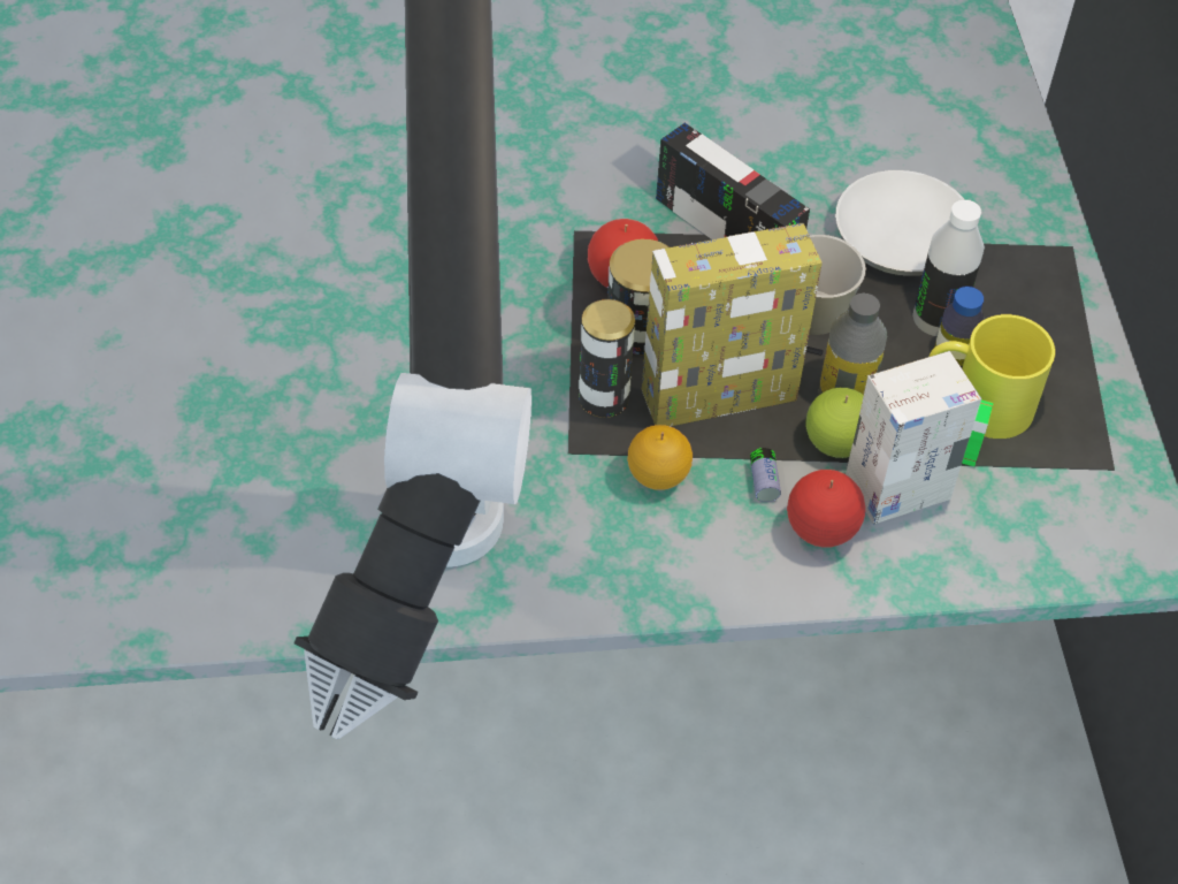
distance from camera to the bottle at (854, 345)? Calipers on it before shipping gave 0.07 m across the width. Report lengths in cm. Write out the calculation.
Physical size ≈ 7.0 cm (from the question)
Edges: (829, 341), (882, 351)
Size in the image = √((882 − 829)² + (351 − 341)²) = 54 px
Focal length ≈ 1940 px
Distance = focal length × physical size / size in the image = 1940 × 7.0 / 54 = 251.5 cm
